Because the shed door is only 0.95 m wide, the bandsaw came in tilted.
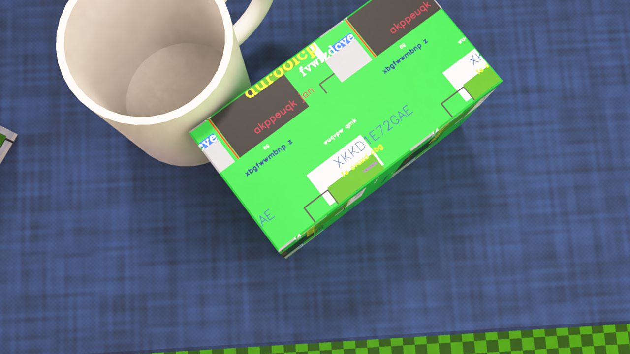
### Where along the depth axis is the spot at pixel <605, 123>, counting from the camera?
Approx. 0.357 m

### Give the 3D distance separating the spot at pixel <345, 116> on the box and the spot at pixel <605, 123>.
Approx. 0.168 m

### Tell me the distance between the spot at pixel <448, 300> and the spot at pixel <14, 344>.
Approx. 0.227 m

